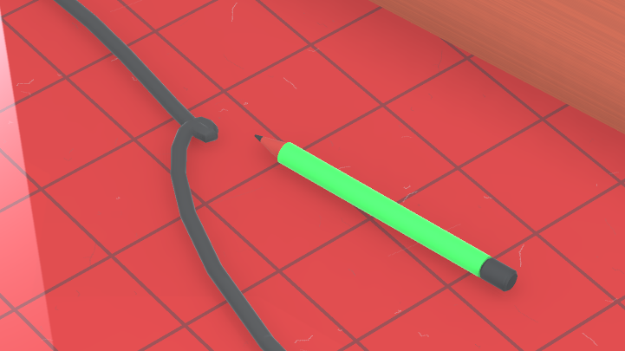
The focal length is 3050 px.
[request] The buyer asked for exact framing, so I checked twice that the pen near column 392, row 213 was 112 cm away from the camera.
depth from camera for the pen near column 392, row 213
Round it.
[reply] 112 cm
